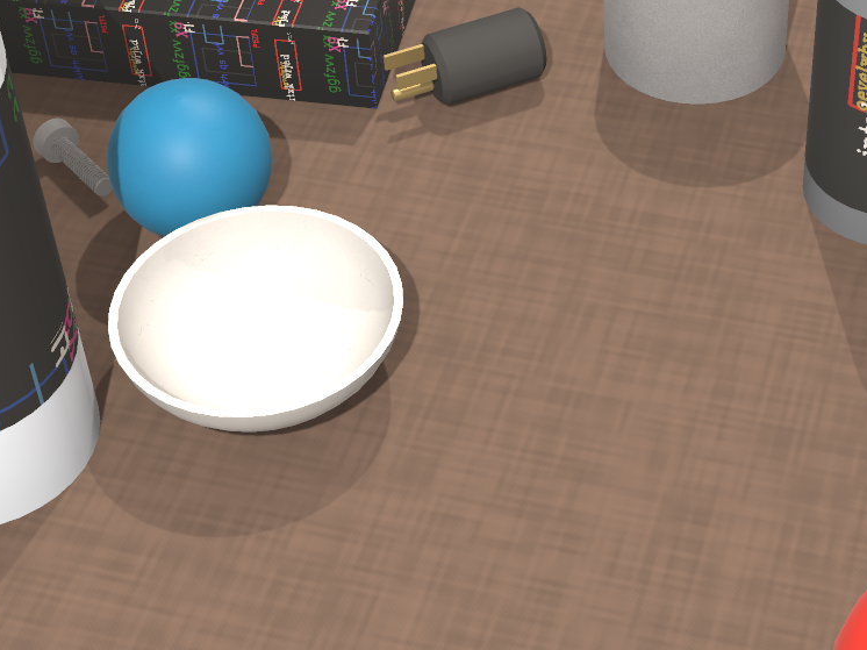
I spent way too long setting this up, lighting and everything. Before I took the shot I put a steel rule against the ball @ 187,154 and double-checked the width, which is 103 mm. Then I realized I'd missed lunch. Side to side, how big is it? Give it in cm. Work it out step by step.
Physical size = 10.3 cm (from the question)
Answer: 10.3 cm
